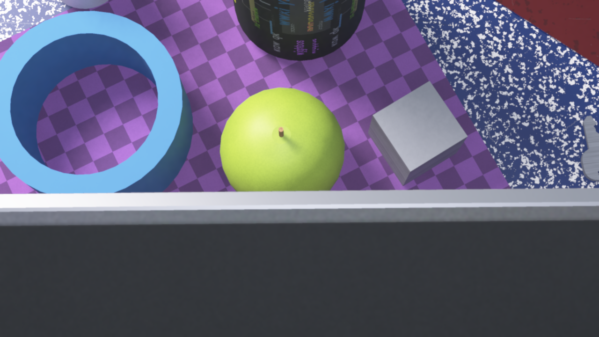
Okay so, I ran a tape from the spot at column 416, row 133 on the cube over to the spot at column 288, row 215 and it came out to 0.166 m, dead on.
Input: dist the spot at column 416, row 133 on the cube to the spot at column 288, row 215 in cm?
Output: Based on your figure, 16.6 centimeters.
